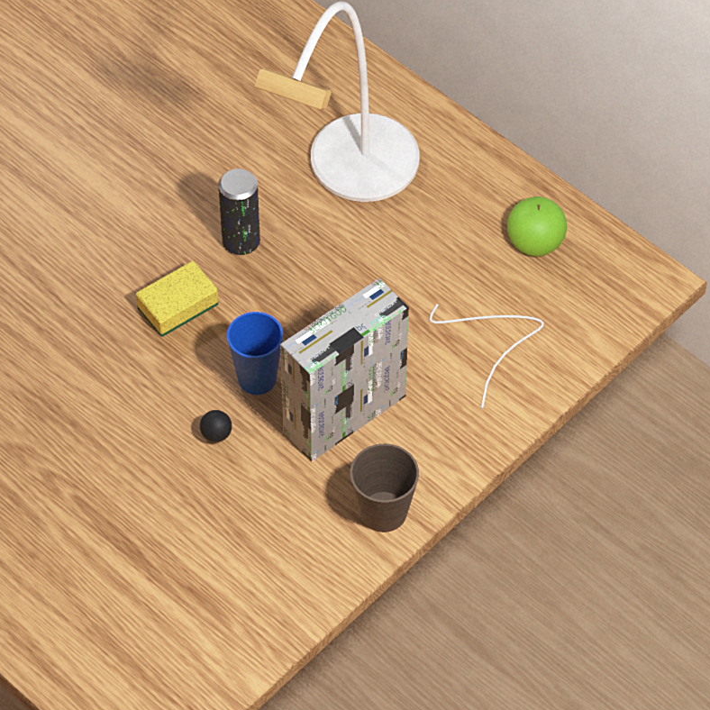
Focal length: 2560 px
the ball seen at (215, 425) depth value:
3.3m
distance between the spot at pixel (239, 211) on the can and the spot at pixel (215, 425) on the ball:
0.3m
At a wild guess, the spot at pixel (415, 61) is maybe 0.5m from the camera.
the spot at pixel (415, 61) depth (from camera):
4.4m
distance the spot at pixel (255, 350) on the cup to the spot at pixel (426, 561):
0.8m
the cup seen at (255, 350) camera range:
3.4m
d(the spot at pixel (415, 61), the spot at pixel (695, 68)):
0.7m
